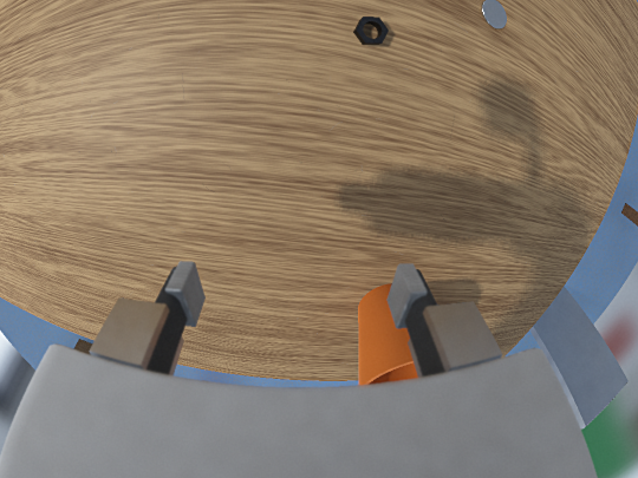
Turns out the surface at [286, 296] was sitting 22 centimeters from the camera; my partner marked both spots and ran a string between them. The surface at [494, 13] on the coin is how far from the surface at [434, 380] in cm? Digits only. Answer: 20.3
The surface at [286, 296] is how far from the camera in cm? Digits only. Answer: 22
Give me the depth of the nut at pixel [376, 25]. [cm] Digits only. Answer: 10.8
